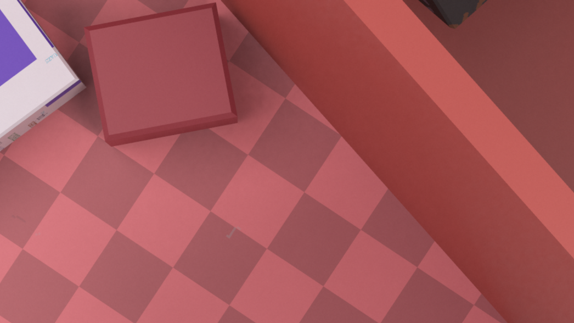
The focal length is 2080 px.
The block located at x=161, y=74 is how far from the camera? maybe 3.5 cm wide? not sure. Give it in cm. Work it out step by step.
Physical size ≈ 3.6 cm
Edge pixels: (95, 87), (227, 62)
Size in the image = √((227 − 95)² + (87 − 62)²) = 134 px
Depth = focal length × physical size / size in the image = 2080 × 3.6 / 134 = 55.9 cm
